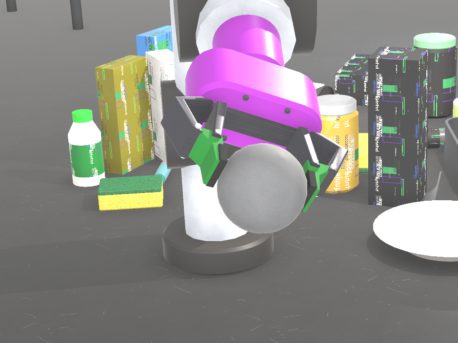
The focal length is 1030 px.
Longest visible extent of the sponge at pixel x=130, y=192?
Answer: about 0.09 m
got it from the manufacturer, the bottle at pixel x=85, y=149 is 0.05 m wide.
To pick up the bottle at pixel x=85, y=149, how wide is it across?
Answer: 0.05 m
